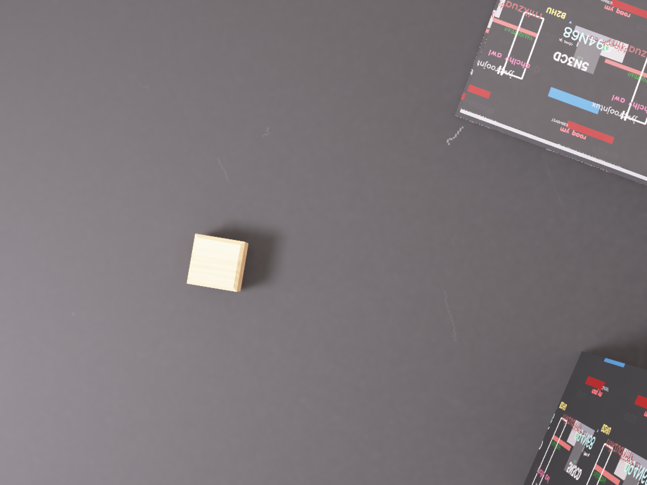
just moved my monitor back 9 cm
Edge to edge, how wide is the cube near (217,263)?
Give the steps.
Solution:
Depth ≈ 38.3 cm
Opposite edges: (191, 258), (244, 267)
Size in the image = √((244 − 191)² + (267 − 258)²) = 54 px
Focal length ≈ 960 px
Actual size = depth × size in the image ÷ focal length = 38.3 × 54 ÷ 960 = 2.2 cm
